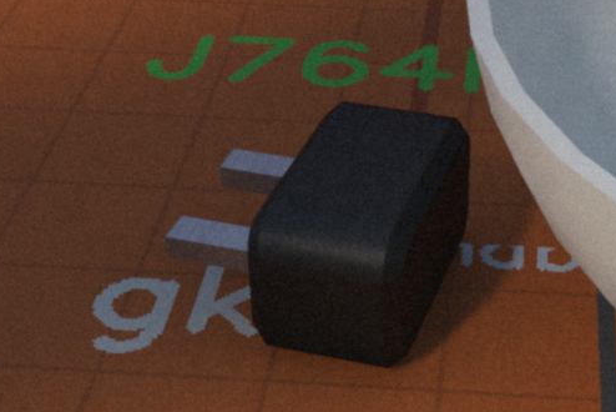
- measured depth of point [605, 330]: 0.23 m
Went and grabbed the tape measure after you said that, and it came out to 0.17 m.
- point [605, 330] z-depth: 0.17 m
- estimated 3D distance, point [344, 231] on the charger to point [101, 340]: 0.04 m
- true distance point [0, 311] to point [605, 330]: 0.07 m
